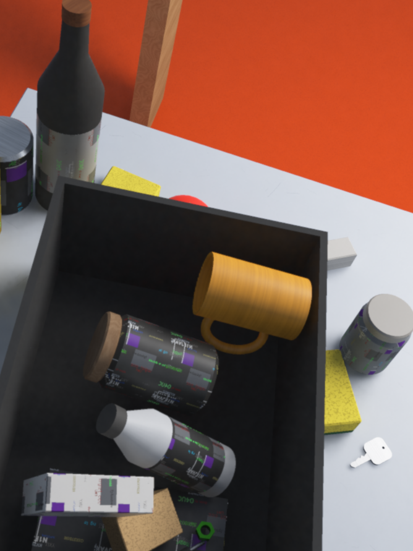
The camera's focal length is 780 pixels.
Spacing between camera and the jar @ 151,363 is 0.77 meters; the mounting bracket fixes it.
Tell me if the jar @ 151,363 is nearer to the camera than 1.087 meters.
Yep.
